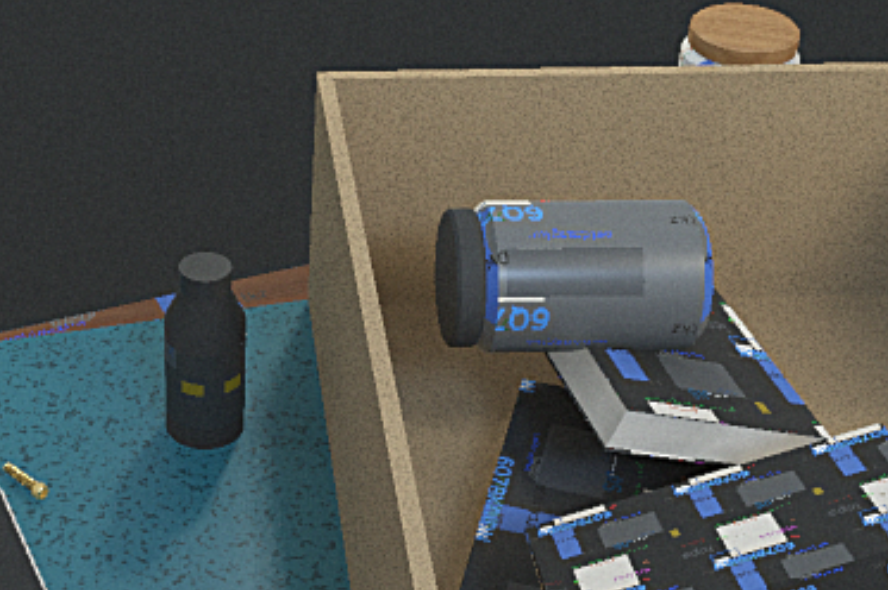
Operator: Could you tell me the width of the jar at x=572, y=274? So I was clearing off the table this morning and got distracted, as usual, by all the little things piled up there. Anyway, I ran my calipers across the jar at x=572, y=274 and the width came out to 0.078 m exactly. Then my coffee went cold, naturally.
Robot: 0.078 m.
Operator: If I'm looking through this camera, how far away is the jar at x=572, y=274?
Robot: 0.934 m.
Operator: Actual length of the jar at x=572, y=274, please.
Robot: 0.141 m.
